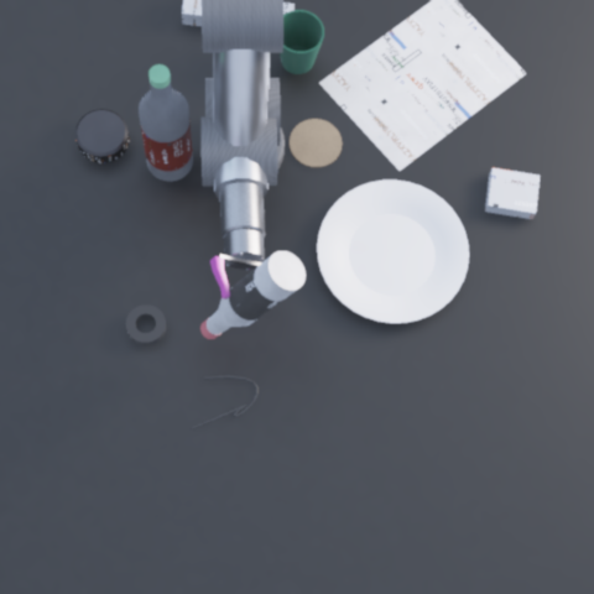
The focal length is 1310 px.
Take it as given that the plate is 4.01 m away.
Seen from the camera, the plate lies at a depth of 4.01 m.
